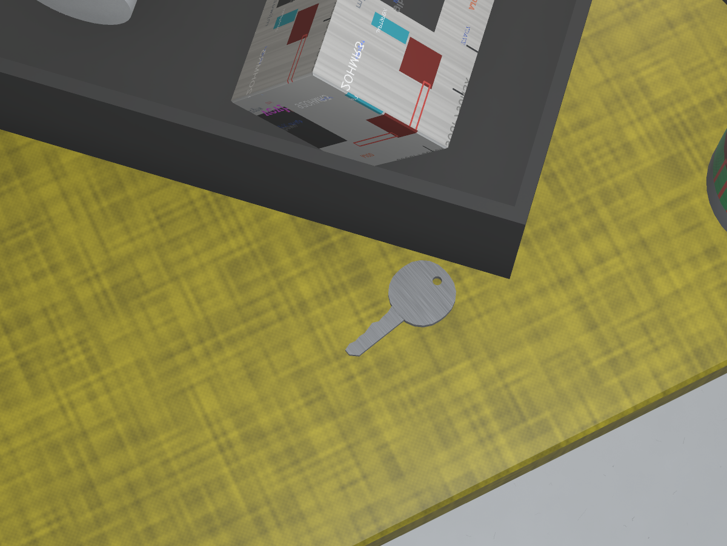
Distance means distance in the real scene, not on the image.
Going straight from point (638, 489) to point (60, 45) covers 79 cm.
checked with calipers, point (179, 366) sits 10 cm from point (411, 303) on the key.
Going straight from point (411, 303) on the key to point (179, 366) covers 10 cm.
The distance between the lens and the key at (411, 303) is 71 cm.
